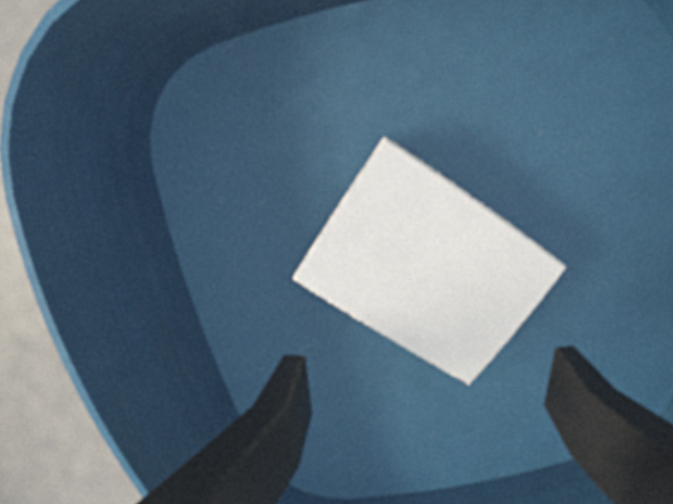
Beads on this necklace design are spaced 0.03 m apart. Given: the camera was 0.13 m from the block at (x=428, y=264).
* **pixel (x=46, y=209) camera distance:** 0.11 m
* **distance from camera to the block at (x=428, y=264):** 0.13 m
